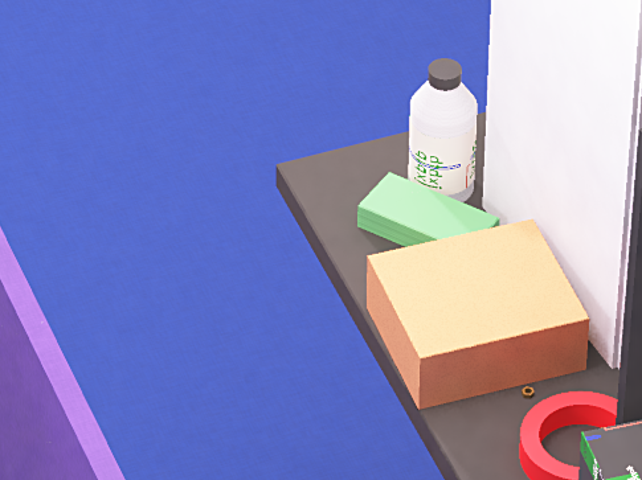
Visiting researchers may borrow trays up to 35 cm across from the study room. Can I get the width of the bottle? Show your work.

Depth ≈ 347.6 cm
Endpoints: (409, 130), (475, 130)
Span in the image = 475 - 409 = 66 px
Focal length ≈ 3880 px
Real span = depth * span in the image / focal length = 347.6 * 66 / 3880 = 5.9 cm
